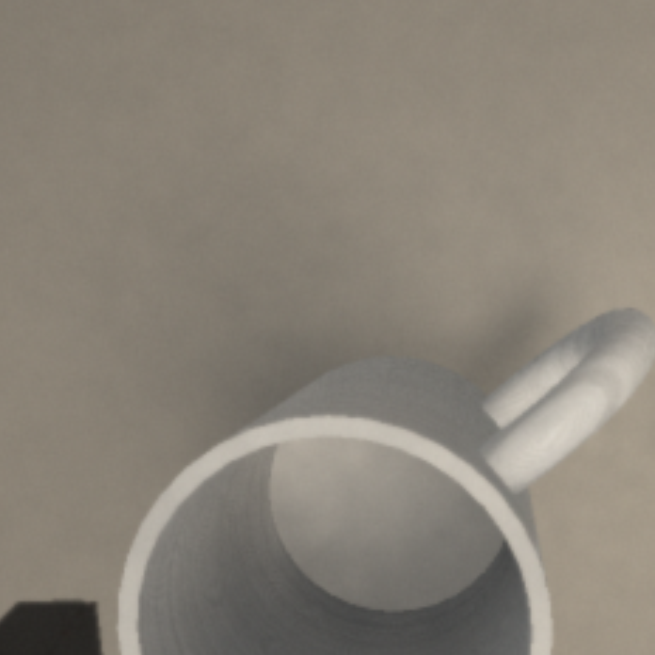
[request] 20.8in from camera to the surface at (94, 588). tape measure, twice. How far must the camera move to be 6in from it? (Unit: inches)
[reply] That would be 14.8in.
